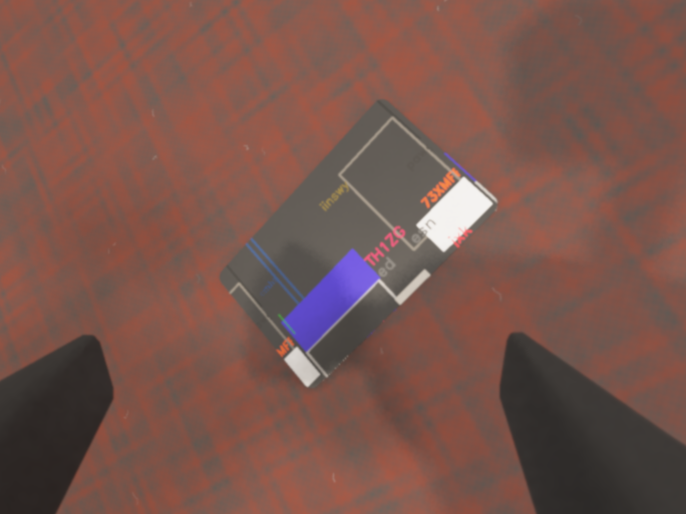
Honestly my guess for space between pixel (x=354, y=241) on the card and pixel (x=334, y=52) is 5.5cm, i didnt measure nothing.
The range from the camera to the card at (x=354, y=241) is 16.9cm.
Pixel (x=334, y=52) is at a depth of 17.8cm.
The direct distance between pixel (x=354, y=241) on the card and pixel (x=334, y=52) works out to 6.7cm.
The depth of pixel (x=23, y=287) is 21.6cm.
